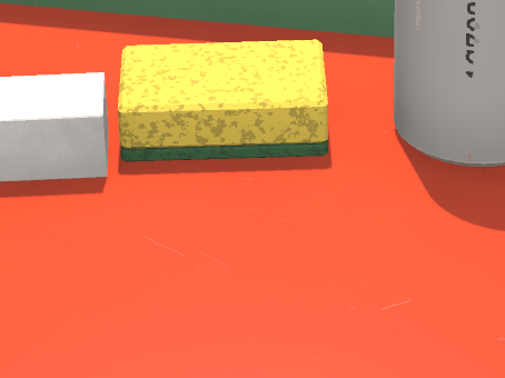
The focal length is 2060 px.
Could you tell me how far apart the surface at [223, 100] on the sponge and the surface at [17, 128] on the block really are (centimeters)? roughly 8.9cm
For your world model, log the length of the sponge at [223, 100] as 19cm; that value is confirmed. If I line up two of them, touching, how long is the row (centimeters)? 38cm
